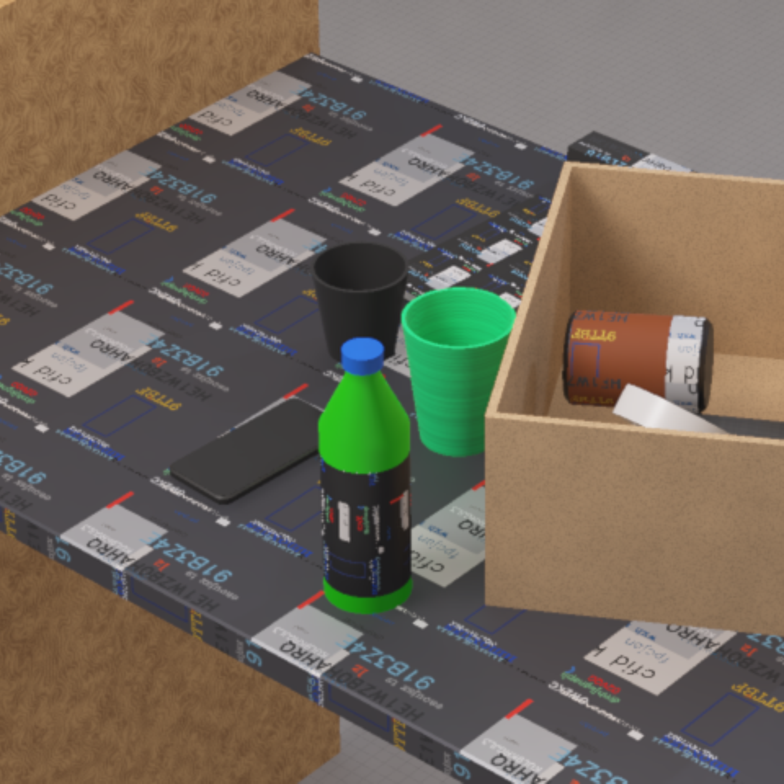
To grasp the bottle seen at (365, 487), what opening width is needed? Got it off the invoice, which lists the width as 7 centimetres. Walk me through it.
Actual size = 7.0 cm (as stated)
Answer: 7.0 cm
